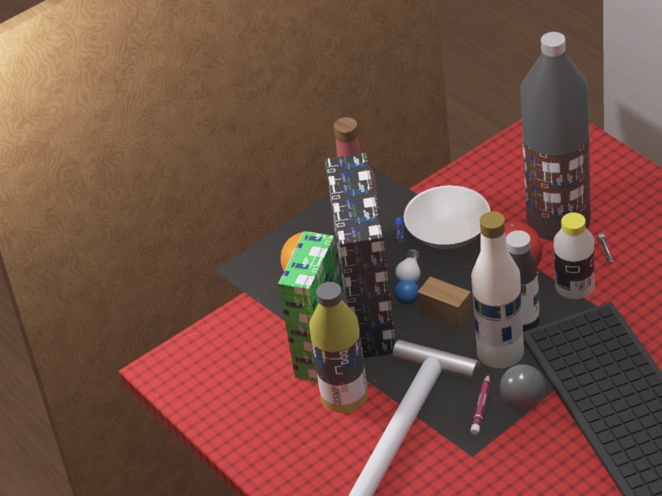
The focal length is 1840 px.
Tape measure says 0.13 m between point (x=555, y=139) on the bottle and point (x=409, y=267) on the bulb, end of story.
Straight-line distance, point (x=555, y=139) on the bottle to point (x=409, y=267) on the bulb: 0.13 m.
